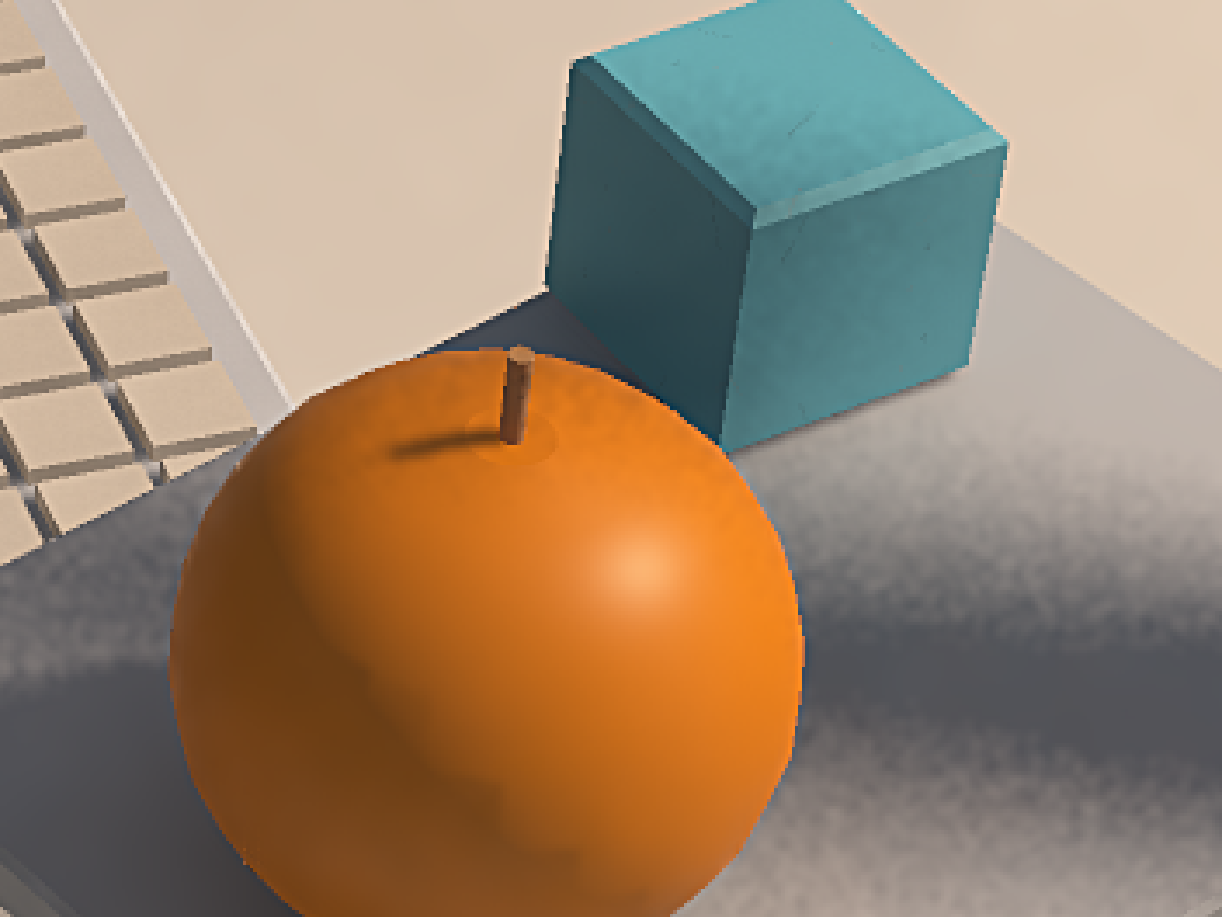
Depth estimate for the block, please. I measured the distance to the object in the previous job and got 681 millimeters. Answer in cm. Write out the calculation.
Physical size ~ 5.6 cm
Endpoints: (551, 289), (1002, 139)
Size in the image = sqrt((1002 - 551)**2 + (289 - 139)**2) = 475 px
Focal length ~ 5540 px
Distance = focal length * physical size / size in the image = 5540 * 5.6 / 475 = 65.3 cm
